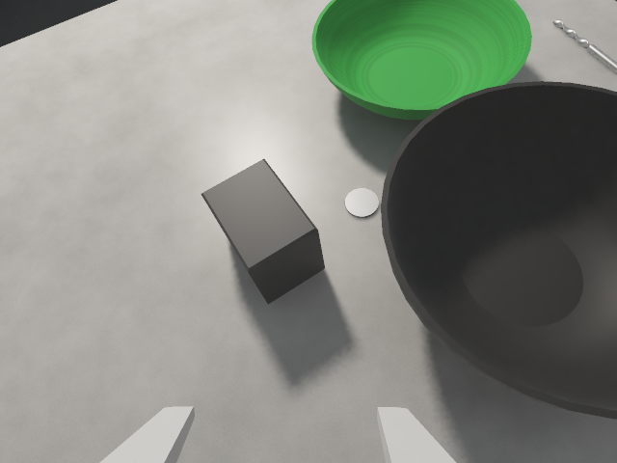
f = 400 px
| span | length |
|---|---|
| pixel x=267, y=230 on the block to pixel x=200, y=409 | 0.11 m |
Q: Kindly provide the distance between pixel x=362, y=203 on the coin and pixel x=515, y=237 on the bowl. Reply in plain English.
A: Straight-line distance, pixel x=362, y=203 on the coin to pixel x=515, y=237 on the bowl: 0.099 m.
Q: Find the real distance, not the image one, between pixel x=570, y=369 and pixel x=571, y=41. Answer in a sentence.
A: Measured point to point, pixel x=570, y=369 and pixel x=571, y=41 are 0.275 m apart.
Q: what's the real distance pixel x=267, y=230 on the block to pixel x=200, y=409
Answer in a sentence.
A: As the crow flies, pixel x=267, y=230 on the block to pixel x=200, y=409 is 0.11 m.
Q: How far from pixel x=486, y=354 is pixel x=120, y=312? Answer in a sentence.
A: The direct distance between pixel x=120, y=312 and pixel x=486, y=354 works out to 0.22 m.
